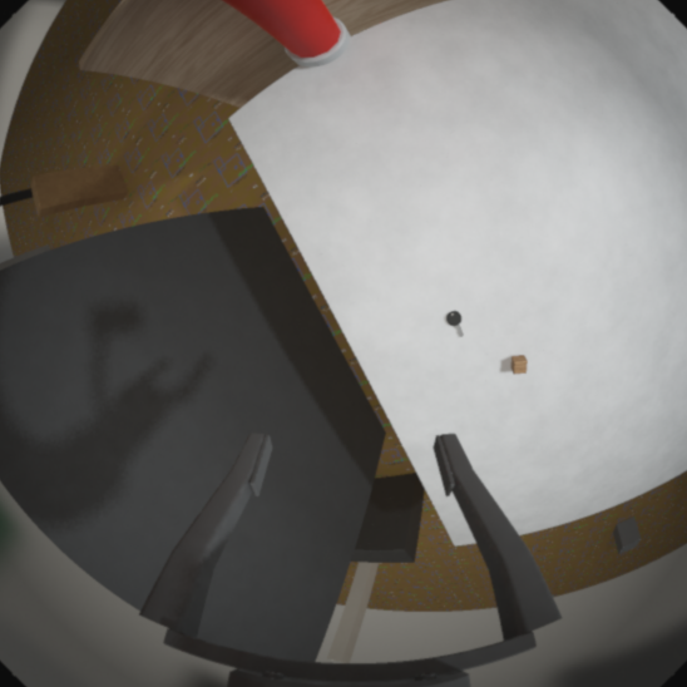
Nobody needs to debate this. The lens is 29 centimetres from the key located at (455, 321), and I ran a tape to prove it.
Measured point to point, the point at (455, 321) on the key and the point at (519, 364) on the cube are 8.7 centimetres apart.
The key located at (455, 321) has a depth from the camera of 29 centimetres.
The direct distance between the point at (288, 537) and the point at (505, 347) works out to 49.3 centimetres.
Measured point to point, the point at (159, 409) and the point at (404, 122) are 45.9 centimetres apart.
